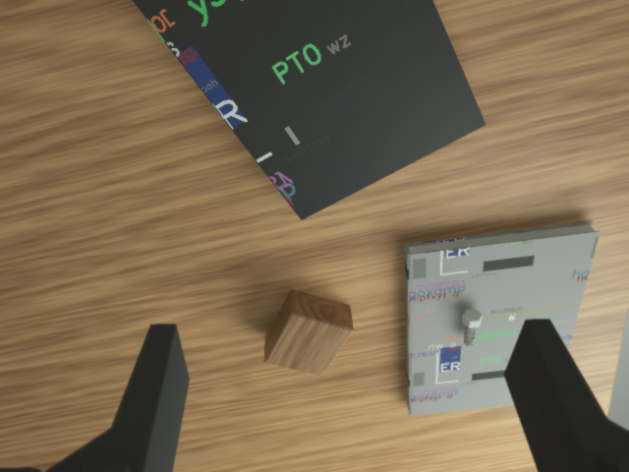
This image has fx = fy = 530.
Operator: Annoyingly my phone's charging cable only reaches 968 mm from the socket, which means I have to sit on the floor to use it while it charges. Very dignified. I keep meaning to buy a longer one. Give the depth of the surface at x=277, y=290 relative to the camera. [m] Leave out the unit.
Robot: 0.385
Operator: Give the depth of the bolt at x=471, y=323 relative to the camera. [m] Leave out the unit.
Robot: 0.381
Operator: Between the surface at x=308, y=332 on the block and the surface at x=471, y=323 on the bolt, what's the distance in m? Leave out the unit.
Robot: 0.117
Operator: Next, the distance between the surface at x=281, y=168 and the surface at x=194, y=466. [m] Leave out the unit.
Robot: 0.357
